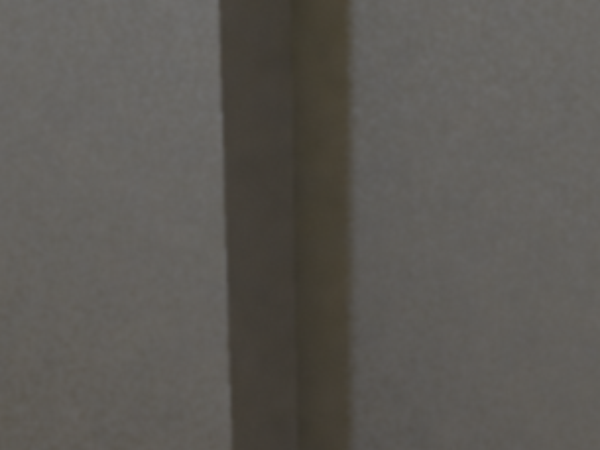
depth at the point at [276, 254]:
807 mm
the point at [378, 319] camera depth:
816 mm
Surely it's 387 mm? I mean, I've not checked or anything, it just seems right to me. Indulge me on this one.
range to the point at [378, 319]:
816 mm
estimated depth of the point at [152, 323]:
809 mm
